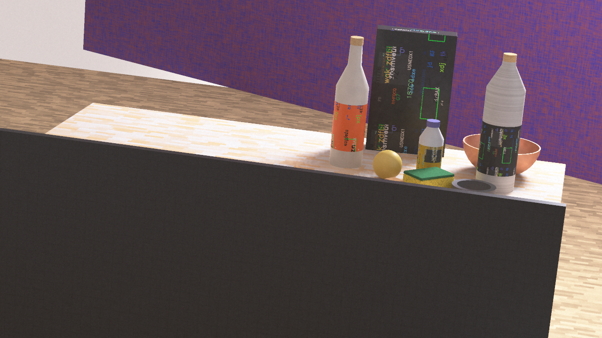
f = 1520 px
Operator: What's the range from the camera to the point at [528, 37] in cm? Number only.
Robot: 712
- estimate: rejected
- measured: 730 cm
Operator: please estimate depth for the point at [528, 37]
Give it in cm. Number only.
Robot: 730
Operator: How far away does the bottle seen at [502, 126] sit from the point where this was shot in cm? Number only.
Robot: 345
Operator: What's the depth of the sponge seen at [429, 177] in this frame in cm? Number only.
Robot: 343
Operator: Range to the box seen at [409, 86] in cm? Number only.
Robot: 372
